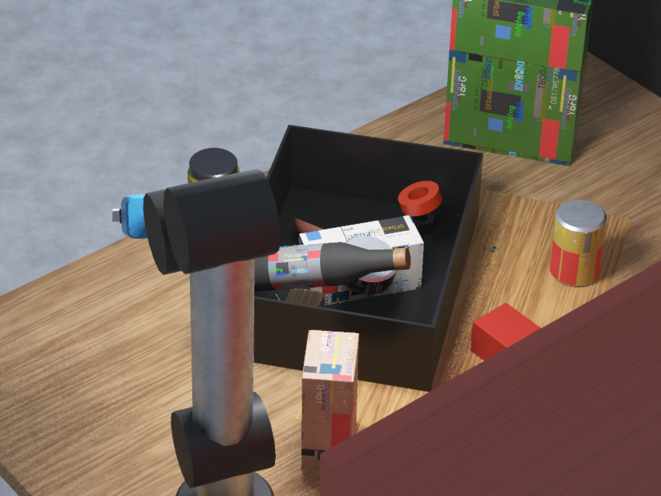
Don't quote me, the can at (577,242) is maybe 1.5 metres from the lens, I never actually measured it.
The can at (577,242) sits 2.81 metres from the camera.
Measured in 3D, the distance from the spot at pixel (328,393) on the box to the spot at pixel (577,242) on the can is 0.52 metres.
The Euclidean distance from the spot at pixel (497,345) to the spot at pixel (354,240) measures 0.25 metres.
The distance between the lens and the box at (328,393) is 2.49 metres.
